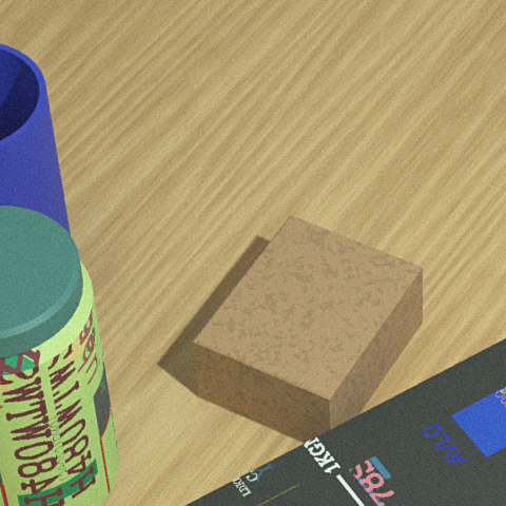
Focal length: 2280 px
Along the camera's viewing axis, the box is 0.964 m out.
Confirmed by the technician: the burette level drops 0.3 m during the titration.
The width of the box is 0.076 m.
